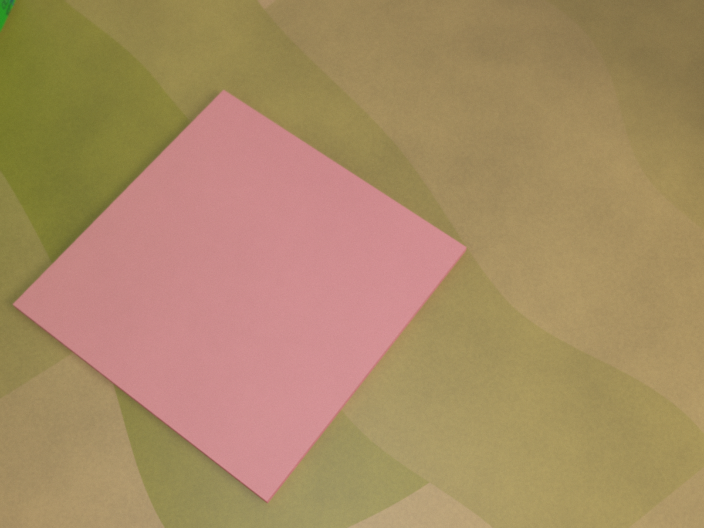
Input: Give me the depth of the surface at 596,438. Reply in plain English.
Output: I'd say 0.235 m.
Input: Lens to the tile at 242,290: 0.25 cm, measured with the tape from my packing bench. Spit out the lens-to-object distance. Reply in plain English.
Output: Roughly 0.249 m. The 0.25 cm figure must have the wrong number or unit.
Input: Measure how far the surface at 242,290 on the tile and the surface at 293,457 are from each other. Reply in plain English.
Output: I'd say 0.045 m.
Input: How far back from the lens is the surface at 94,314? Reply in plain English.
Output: It's roughly 0.246 m from the lens.
